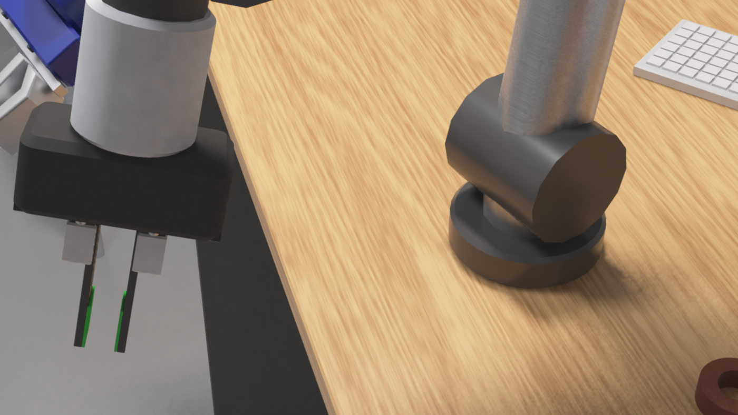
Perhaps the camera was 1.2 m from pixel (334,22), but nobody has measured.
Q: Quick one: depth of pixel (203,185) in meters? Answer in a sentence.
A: Relative to the camera, pixel (203,185) sits at a depth of 0.54 m.
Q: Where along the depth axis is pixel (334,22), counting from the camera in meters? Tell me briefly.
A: The camera depth at pixel (334,22) is 1.377 m.
